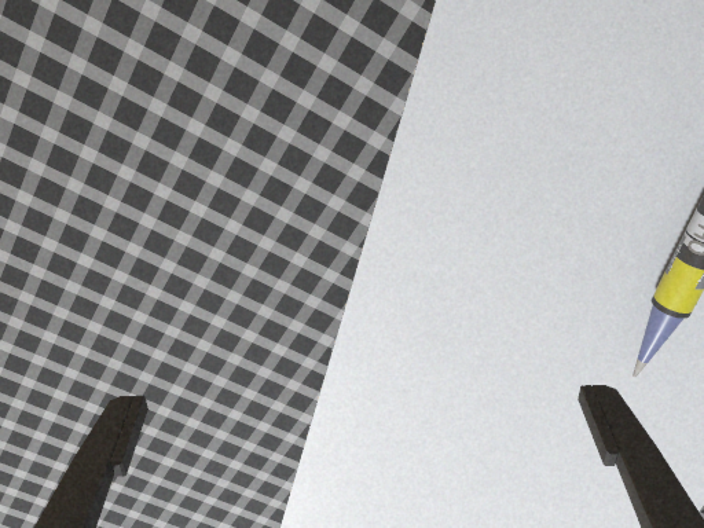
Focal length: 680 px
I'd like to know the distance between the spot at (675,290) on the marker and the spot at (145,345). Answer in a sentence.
The 3D distance between the spot at (675,290) on the marker and the spot at (145,345) comes to 25.3 cm.
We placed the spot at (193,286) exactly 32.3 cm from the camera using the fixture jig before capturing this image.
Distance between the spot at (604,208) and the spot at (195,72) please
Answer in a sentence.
Measured in 3D, the distance from the spot at (604,208) to the spot at (195,72) is 18.5 cm.
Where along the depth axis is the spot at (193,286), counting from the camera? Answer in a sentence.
Seen from the camera, the spot at (193,286) lies at a depth of 32.3 cm.
